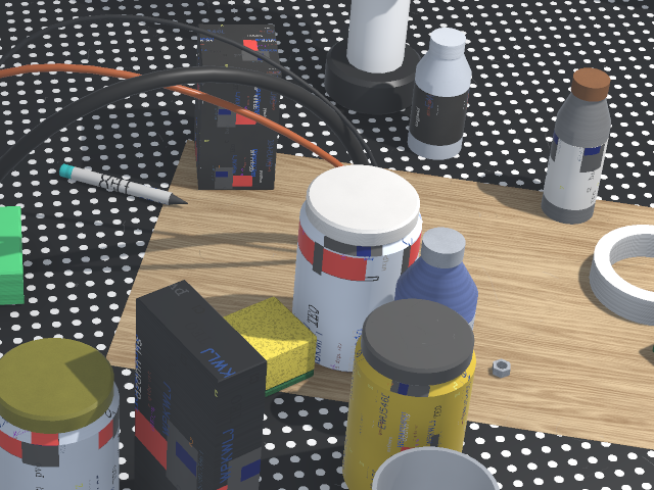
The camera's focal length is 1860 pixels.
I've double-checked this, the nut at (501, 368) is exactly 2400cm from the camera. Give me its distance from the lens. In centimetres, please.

I think there's been a mix-up: it looks like 141cm, not 2400cm.

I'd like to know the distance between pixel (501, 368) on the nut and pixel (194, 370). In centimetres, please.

34.5cm.

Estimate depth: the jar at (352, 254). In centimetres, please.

131.9cm.

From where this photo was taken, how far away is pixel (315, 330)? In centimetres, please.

137.4cm.

